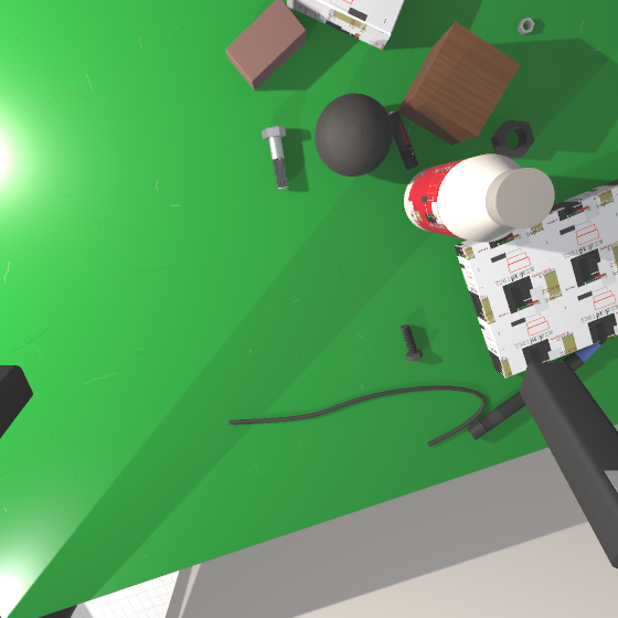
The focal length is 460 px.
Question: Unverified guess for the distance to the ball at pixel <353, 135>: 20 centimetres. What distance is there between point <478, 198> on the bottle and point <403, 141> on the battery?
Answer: About 12.5 centimetres

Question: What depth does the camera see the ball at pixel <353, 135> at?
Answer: About 30.7 centimetres

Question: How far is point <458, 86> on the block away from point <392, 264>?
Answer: About 14 centimetres

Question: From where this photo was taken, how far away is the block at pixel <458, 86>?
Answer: About 30.7 centimetres

